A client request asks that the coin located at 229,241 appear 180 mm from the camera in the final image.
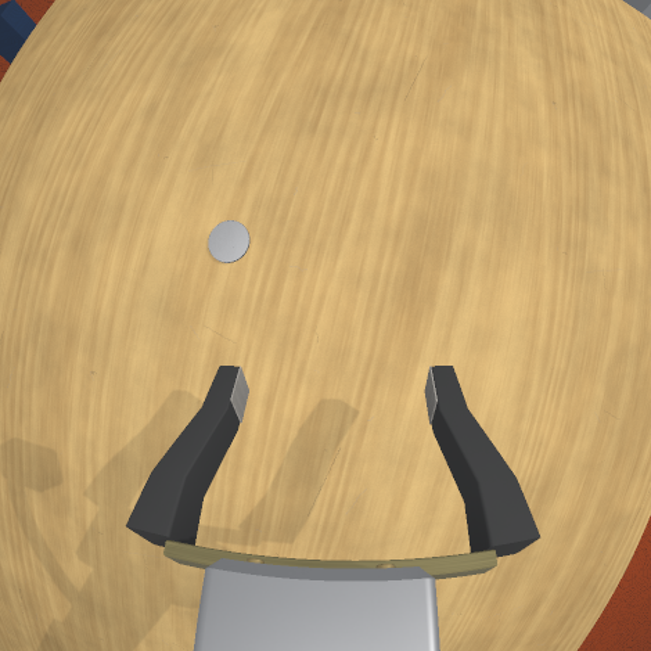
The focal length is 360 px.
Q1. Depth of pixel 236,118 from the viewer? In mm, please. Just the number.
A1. 203

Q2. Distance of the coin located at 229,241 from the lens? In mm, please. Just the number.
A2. 200

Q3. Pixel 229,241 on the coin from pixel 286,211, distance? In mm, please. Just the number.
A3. 37

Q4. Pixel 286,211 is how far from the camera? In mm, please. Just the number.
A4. 201

